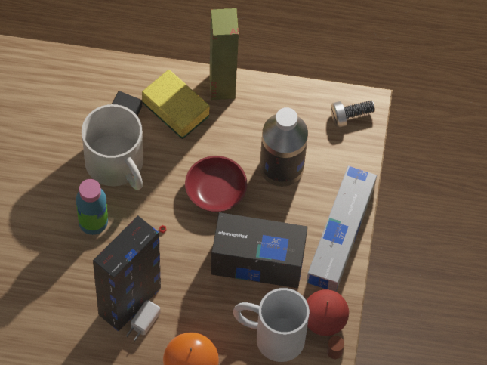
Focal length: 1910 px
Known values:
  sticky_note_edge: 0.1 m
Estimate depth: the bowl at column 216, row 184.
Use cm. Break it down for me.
True span ≈ 9.0 cm
Edges: (185, 183), (247, 183)
Span in pixels = 247 - 185 = 62 px
Distance = focal length · true span / span in pixels = 1910 · 9.0 / 62 = 277.3 cm
